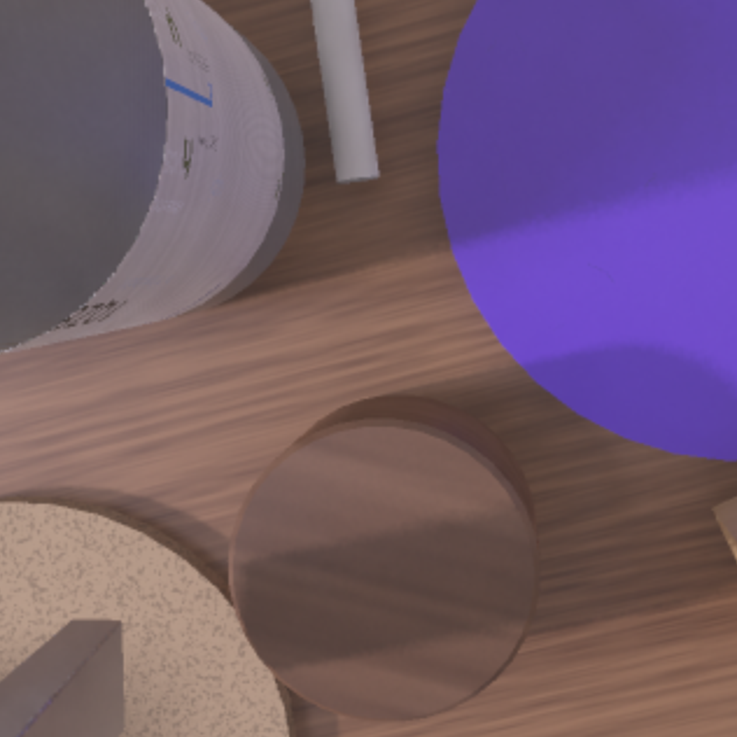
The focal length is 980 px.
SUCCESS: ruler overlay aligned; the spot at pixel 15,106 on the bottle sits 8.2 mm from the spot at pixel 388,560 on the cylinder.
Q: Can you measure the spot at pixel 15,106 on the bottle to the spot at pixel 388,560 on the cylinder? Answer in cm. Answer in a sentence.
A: Roughly 8.2 cm. The 8.2 mm figure must have the wrong number or unit.
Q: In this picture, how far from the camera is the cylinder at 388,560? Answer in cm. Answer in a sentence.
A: That's 13.7 cm.
